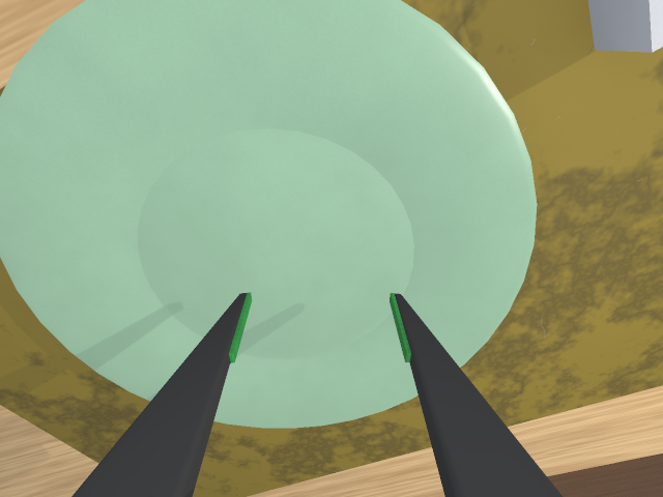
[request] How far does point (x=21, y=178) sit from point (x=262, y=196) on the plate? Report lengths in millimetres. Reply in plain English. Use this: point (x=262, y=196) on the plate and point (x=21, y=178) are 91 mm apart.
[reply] As the crow flies, point (x=262, y=196) on the plate to point (x=21, y=178) is 91 mm.
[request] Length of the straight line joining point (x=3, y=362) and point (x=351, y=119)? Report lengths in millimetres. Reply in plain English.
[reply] The Euclidean distance from point (x=3, y=362) to point (x=351, y=119) measures 251 mm.
